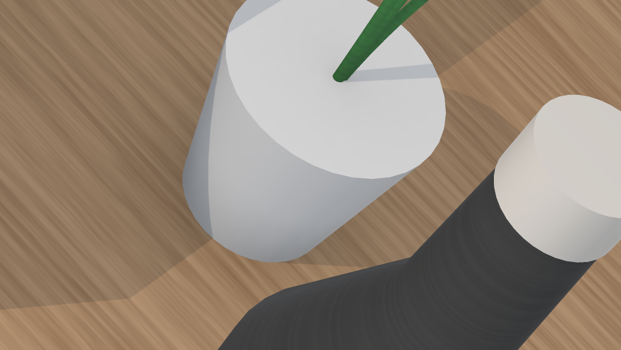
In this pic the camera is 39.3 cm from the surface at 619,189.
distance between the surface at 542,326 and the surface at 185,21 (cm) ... 18.8
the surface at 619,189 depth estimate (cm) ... 39.3
